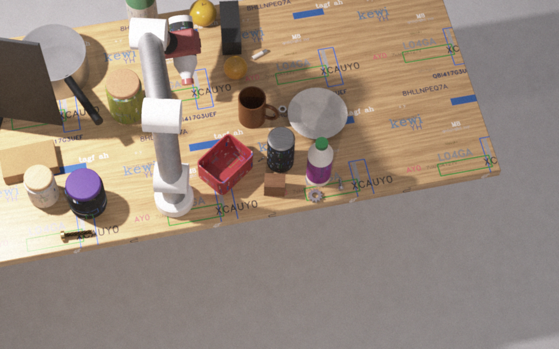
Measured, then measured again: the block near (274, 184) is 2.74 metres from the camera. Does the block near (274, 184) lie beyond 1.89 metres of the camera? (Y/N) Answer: Y
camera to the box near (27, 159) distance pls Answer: 2.77 metres
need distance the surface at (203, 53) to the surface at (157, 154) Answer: 0.53 metres
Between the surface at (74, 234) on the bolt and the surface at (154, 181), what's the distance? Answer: 0.25 metres
